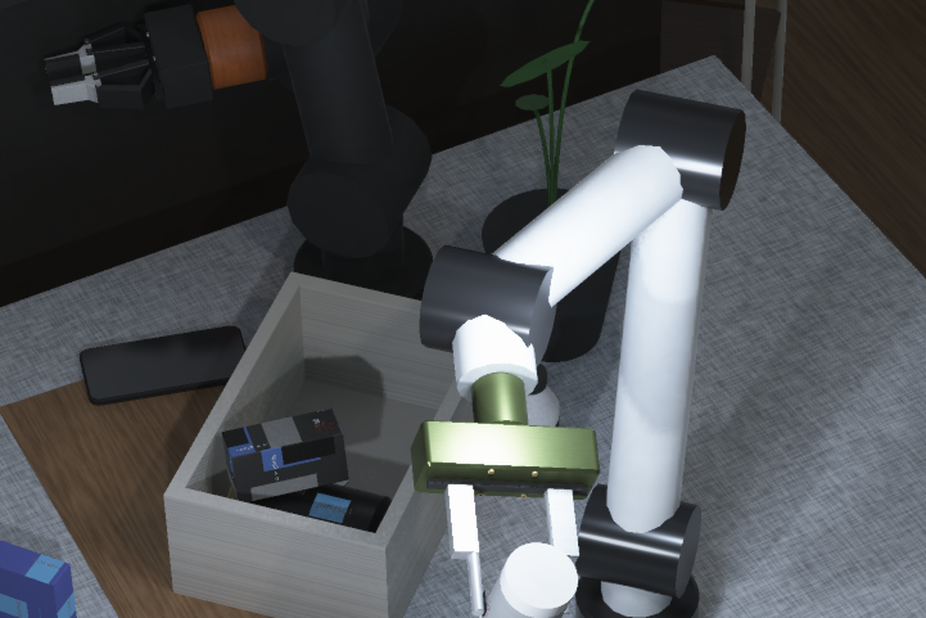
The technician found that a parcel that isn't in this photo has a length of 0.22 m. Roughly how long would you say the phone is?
About 0.15 m.
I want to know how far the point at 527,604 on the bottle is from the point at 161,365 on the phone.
About 0.84 m.
